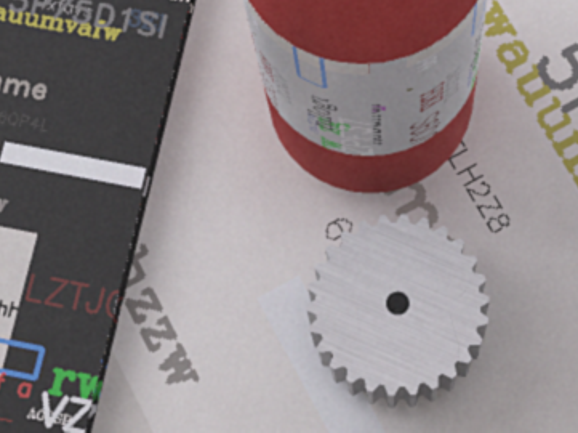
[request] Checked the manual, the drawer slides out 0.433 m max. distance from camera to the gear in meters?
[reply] 0.475 m
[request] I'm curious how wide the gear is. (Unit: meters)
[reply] 0.048 m
